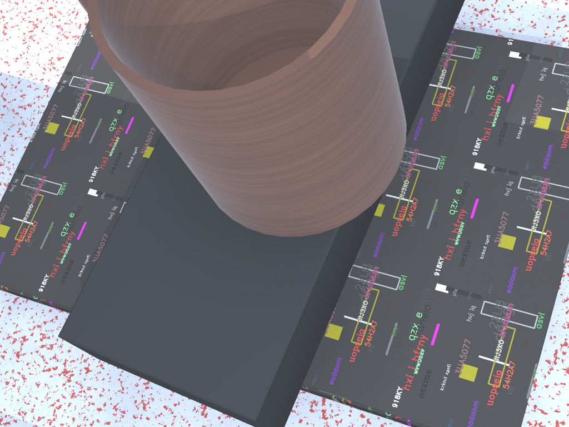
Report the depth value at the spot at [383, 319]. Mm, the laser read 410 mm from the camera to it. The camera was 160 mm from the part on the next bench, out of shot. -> 410 mm.
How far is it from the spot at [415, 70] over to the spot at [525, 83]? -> 61 mm.
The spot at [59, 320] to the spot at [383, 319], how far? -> 171 mm.
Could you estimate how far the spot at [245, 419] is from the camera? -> 377 mm.
